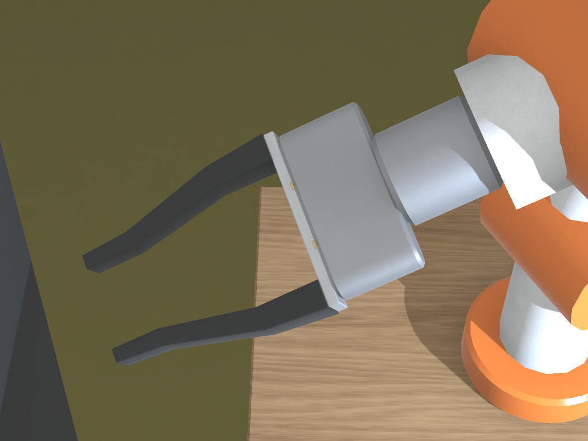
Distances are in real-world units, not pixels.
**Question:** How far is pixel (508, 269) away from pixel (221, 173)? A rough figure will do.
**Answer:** 51 centimetres.

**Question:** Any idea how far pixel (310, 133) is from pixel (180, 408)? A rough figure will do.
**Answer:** 120 centimetres.

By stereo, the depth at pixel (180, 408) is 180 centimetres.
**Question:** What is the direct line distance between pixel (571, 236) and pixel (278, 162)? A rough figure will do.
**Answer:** 30 centimetres.

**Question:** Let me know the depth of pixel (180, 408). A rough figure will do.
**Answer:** 180 centimetres.

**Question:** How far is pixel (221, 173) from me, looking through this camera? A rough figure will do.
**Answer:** 64 centimetres.

